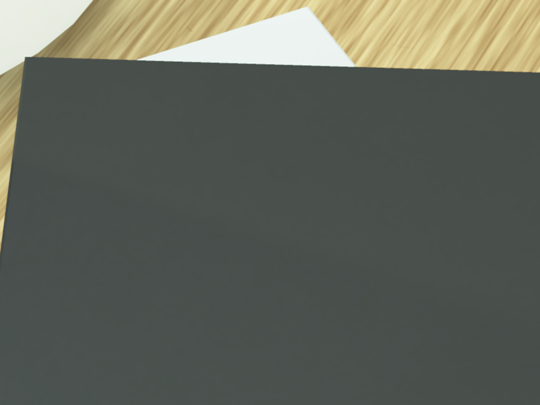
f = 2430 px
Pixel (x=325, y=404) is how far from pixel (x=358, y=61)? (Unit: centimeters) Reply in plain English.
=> 24.6 cm
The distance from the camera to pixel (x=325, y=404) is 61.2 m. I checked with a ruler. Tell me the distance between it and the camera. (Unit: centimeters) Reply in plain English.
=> That 61.2 m doesn't fit this picture. I'd estimate 61.2 cm.
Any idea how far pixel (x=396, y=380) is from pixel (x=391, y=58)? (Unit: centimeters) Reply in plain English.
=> My estimate is 24 cm.
